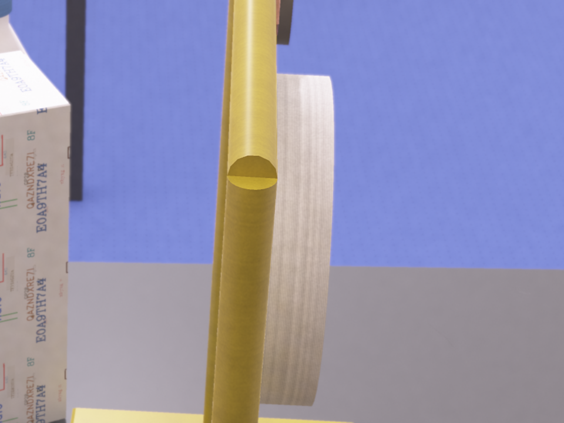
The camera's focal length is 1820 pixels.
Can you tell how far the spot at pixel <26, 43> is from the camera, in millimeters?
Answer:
3634mm.
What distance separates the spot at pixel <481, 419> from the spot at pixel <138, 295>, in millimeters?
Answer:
234mm.
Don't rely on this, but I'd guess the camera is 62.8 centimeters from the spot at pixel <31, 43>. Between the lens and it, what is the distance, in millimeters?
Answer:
3638mm.
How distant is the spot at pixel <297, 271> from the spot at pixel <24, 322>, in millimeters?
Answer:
488mm.
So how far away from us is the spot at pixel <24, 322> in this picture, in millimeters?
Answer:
984mm.
